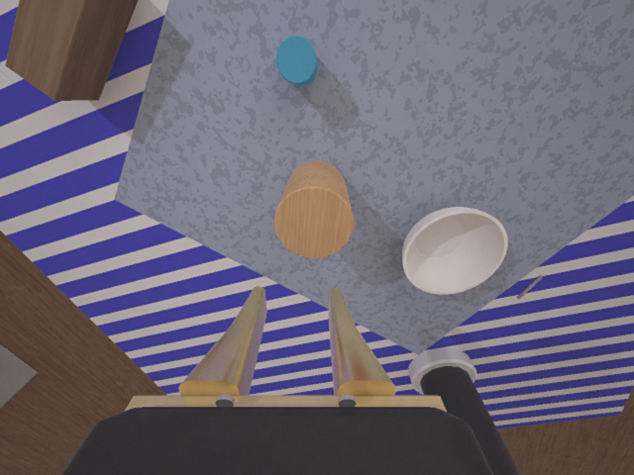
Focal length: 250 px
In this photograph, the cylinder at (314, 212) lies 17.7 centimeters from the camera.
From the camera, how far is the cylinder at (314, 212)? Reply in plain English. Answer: Seen from the camera, the cylinder at (314, 212) lies at a depth of 17.7 centimeters.
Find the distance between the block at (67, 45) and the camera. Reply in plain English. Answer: The block at (67, 45) is at a depth of 16.5 centimeters.
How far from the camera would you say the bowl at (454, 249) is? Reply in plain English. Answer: Relative to the camera, the bowl at (454, 249) sits at a depth of 27.5 centimeters.
